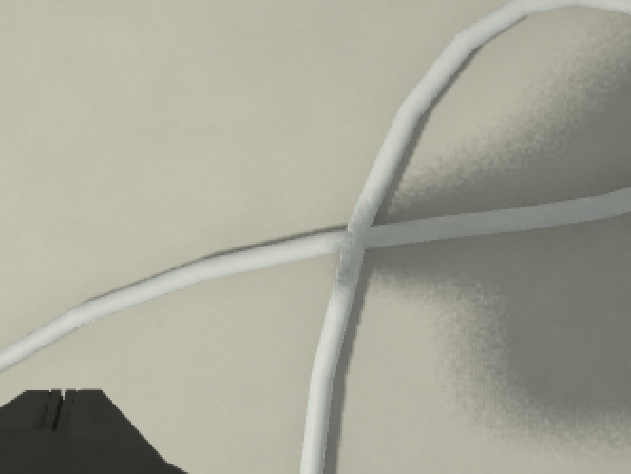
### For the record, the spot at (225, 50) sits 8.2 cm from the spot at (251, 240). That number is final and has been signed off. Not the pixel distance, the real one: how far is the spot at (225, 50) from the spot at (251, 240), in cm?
8.2

